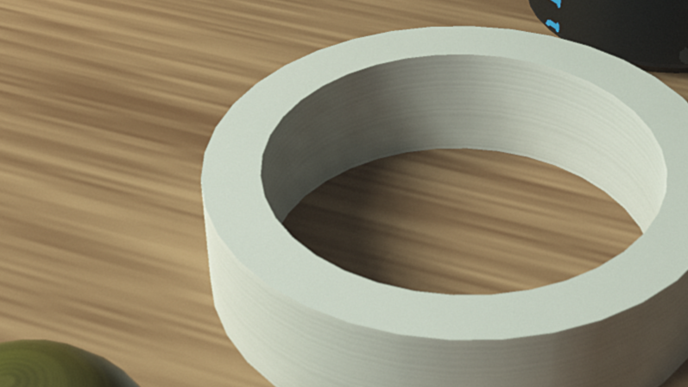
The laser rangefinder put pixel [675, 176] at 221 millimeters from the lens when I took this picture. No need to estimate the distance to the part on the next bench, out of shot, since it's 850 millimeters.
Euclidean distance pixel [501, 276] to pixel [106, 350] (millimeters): 58
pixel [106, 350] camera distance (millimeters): 222
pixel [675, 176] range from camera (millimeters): 221
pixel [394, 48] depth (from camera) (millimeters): 249
